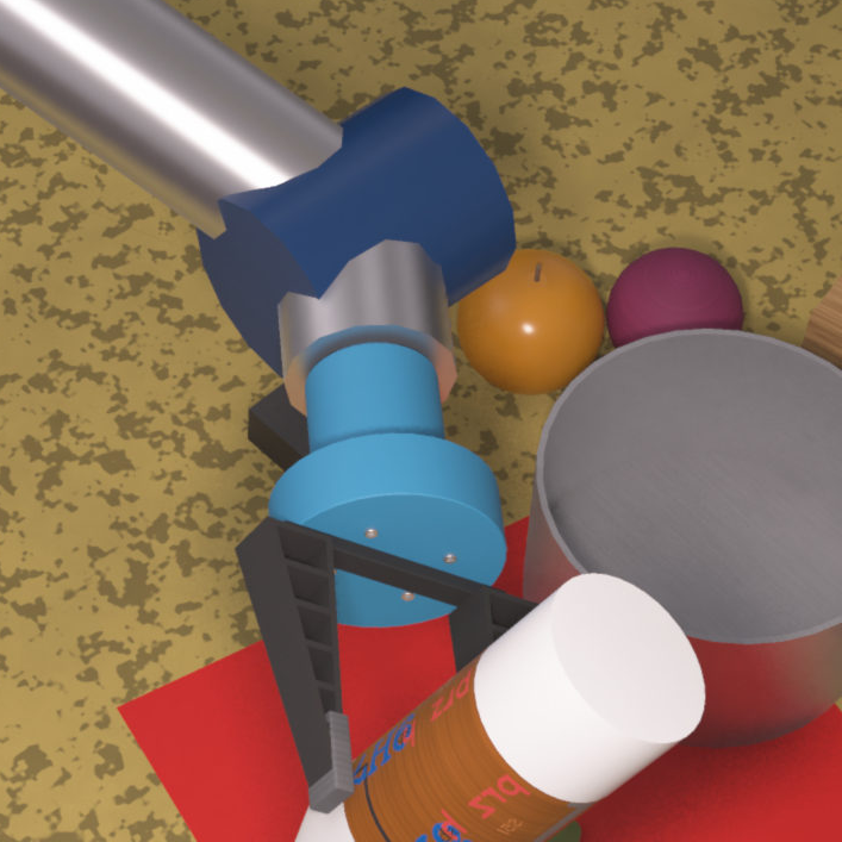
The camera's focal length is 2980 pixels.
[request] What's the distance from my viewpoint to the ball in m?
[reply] About 1.43 m from the camera.
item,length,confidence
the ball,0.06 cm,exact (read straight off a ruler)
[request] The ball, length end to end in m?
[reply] 0.06 cm can't be right. It looks like about 0.06 m.
